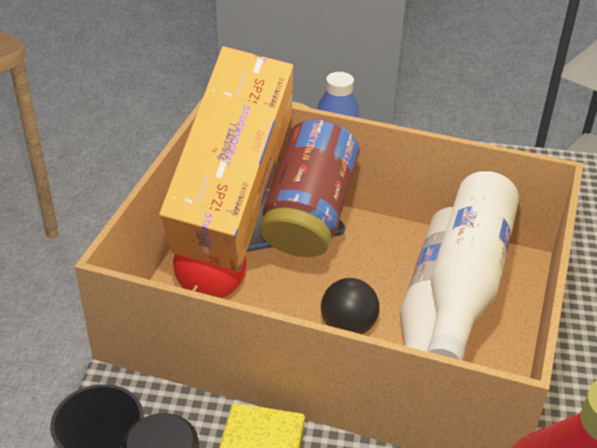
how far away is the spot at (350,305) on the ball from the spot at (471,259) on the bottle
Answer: approximately 12.2 cm
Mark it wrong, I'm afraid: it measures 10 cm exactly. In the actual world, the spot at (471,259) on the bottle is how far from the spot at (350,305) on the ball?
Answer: 10 cm
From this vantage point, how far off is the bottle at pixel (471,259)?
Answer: approximately 64.5 cm
